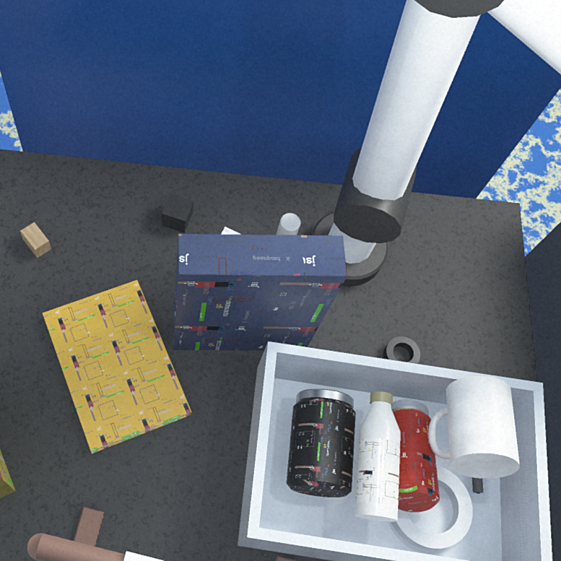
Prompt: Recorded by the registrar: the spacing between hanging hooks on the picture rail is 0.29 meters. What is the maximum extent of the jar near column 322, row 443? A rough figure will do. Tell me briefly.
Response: I'd say 0.14 meters.

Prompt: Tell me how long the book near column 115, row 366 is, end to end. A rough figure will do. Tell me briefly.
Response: Maybe 0.23 meters.

